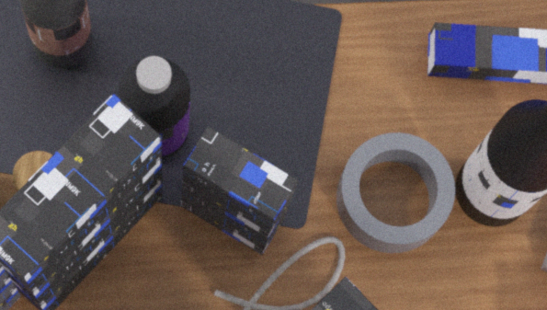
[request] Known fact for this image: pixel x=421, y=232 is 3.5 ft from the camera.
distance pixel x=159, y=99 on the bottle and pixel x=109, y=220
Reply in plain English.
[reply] Straight line: 0.3 ft.
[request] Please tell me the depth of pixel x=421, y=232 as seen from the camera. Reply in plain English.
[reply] Depth: 3.5 ft.
